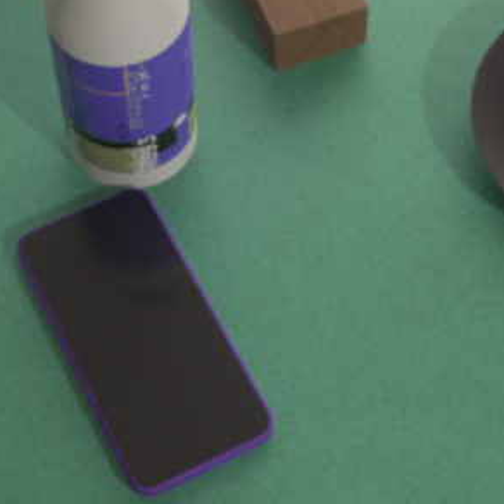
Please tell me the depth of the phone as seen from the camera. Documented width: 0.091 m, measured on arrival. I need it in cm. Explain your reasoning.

Real size ≈ 9.1 cm (your figure)
Edge pixels: (74, 373), (210, 305)
Size in pixels = √((210 − 74)² + (373 − 305)²) = 152 px
Focal length ≈ 1620 px
Distance from the camera = focal length × real size ÷ size in pixels = 1620 × 9.1 ÷ 152 = 97.0 cm
